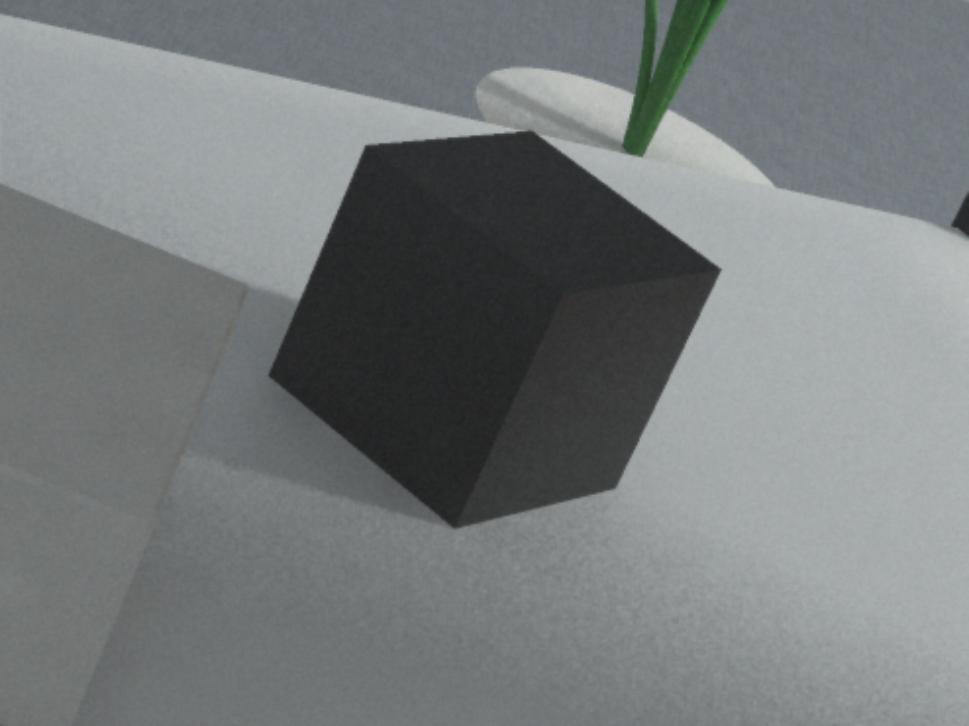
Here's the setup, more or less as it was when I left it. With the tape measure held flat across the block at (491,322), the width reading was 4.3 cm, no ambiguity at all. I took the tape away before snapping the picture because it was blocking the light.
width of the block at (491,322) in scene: 4.3 cm
